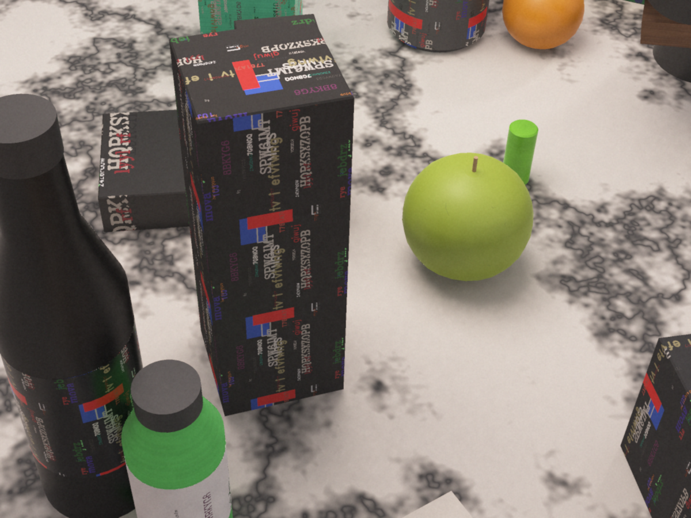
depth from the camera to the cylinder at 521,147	697 mm.
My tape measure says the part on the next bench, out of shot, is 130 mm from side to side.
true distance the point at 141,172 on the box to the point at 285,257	205 mm.
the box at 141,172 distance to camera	677 mm.
